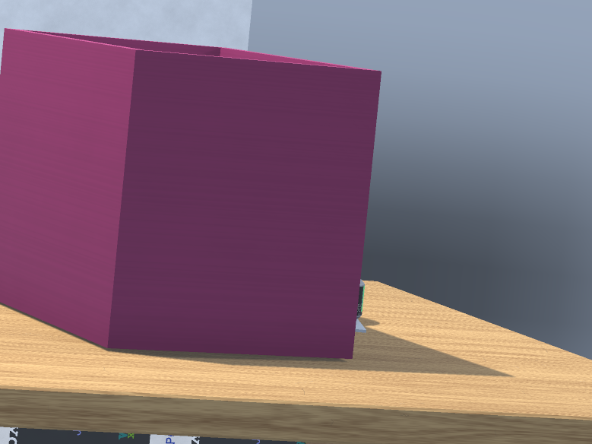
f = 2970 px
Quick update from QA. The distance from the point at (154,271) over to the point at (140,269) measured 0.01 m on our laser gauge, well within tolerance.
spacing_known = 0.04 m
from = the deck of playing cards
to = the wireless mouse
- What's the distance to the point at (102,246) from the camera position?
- 1.89 m
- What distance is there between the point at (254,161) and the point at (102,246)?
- 0.11 m
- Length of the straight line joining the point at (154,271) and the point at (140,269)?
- 0.01 m
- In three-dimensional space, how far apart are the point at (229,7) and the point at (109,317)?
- 3.25 m
